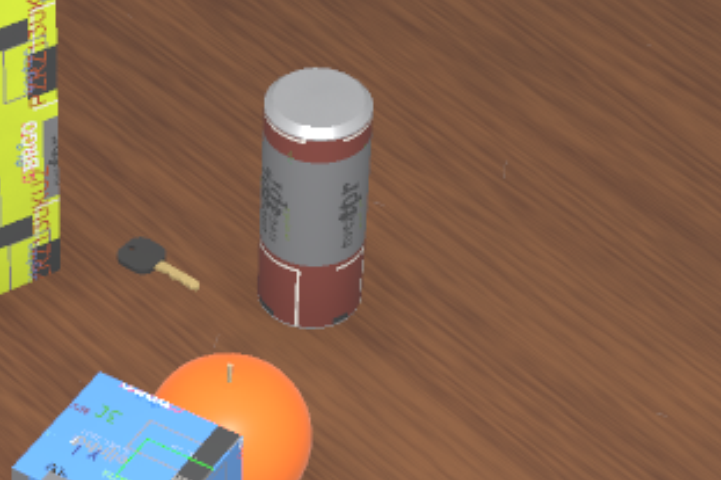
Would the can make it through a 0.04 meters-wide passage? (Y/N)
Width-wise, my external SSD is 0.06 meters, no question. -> N
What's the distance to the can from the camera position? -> 1.74 meters
